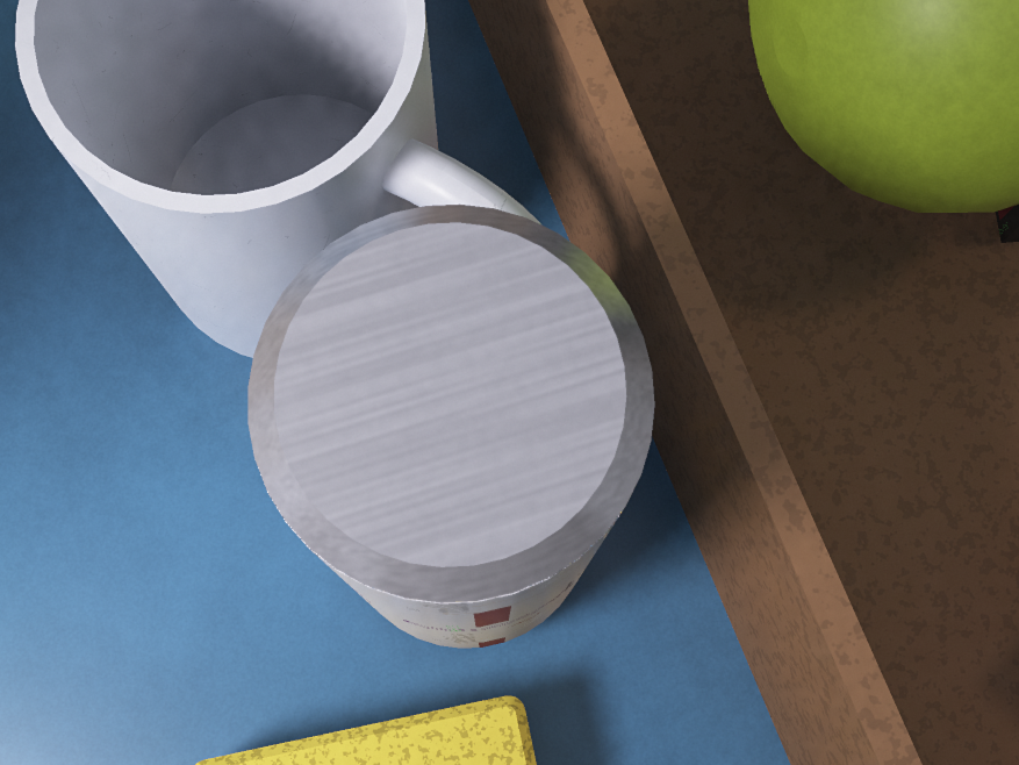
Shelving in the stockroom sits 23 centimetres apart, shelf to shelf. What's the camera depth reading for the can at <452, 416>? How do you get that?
Actual size ~ 5.3 cm
Opposite edges: (287, 286), (610, 529)
Apparent size = sqrt((610 - 287)**2 + (529 - 286)**2) = 404 px
Focal length ~ 1430 px
Depth = focal length * actual size / apparent size = 1430 * 5.3 / 404 = 18.8 cm
